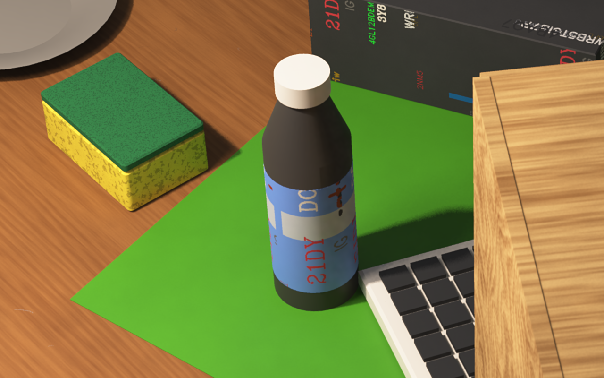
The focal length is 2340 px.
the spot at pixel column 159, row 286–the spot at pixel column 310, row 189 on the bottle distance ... 134 mm.
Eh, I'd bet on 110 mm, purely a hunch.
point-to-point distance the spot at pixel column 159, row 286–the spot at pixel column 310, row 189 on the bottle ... 134 mm.
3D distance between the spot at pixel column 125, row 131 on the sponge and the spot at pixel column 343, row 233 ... 173 mm.
